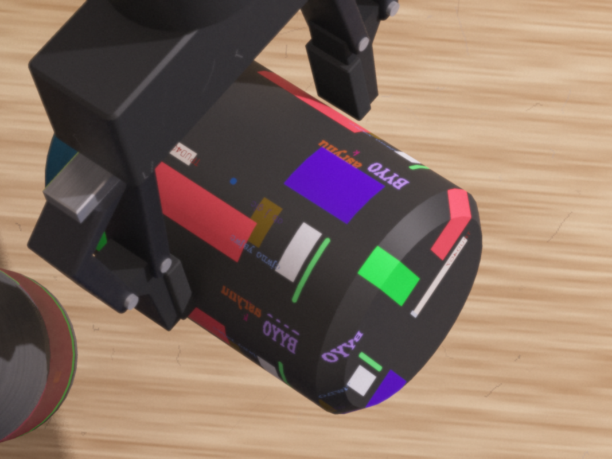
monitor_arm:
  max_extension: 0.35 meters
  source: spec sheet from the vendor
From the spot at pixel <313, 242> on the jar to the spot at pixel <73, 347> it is 0.16 meters.
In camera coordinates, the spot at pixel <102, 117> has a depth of 0.8 meters.
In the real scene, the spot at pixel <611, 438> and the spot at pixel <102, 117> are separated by 0.31 meters, point to point.
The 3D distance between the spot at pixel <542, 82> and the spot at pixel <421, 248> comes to 0.17 meters.
